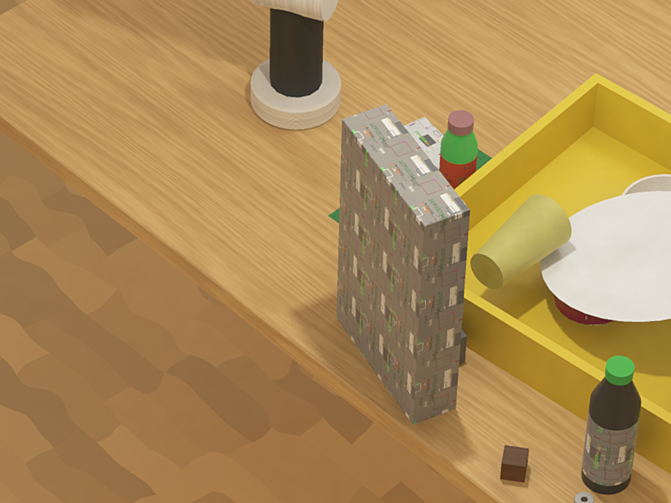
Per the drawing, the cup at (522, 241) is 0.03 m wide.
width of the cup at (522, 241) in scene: 0.03 m
